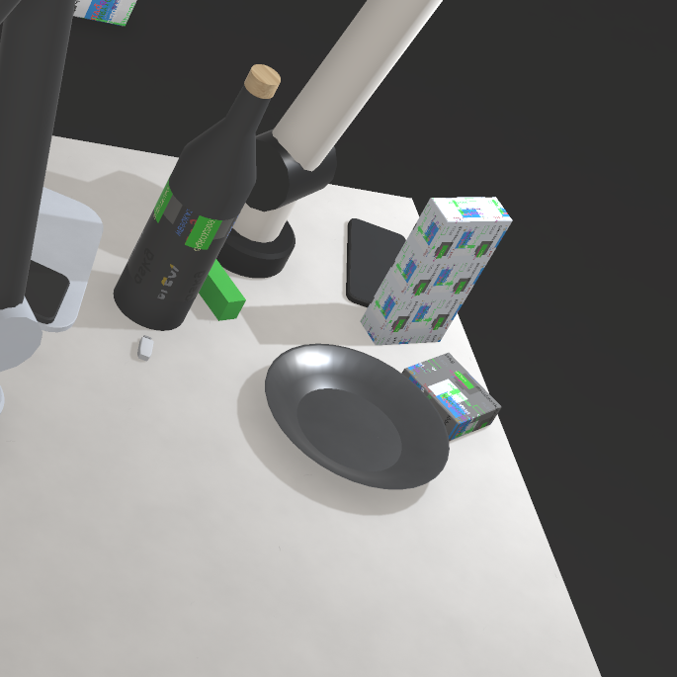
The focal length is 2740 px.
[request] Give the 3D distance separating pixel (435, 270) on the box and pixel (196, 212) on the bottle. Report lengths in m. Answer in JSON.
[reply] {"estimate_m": 0.3}
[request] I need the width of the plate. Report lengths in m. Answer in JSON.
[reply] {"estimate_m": 0.2}
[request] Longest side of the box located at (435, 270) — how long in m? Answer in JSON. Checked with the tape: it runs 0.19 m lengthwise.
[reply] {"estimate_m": 0.19}
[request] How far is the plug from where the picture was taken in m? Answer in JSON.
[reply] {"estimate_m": 2.71}
